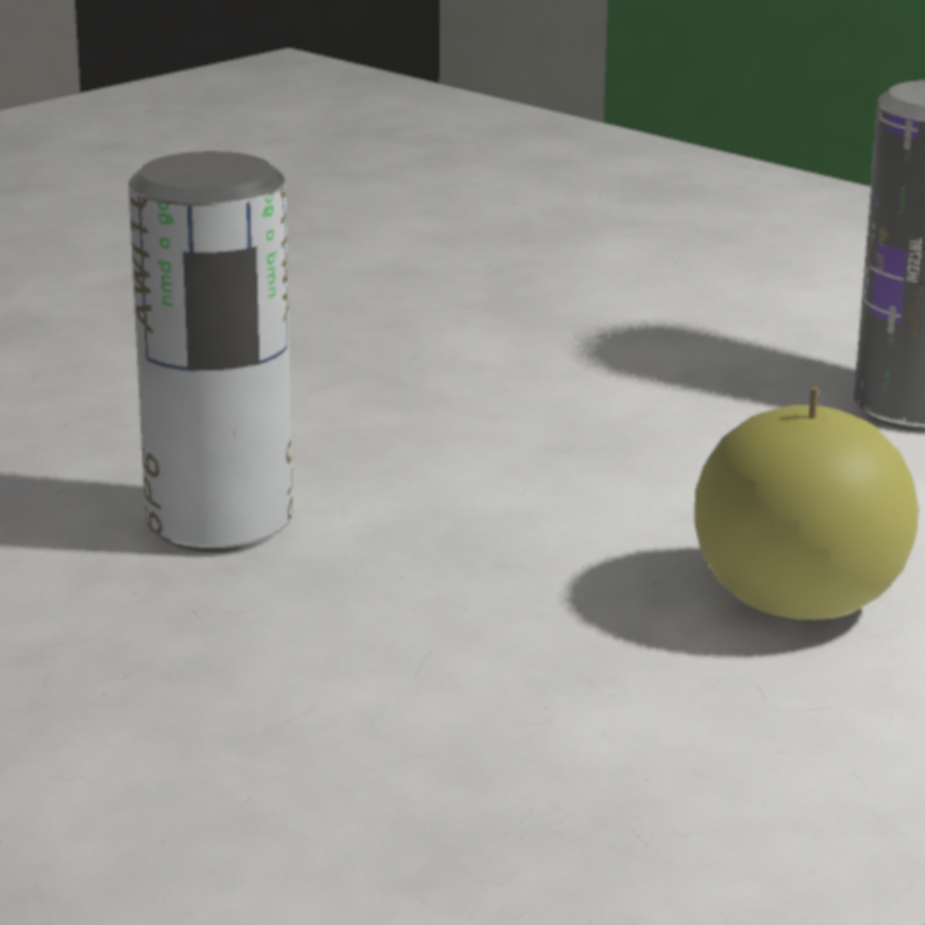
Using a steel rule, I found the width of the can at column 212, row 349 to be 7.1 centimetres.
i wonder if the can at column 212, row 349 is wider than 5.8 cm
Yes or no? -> yes
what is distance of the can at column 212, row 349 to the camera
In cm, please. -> around 99.2 cm
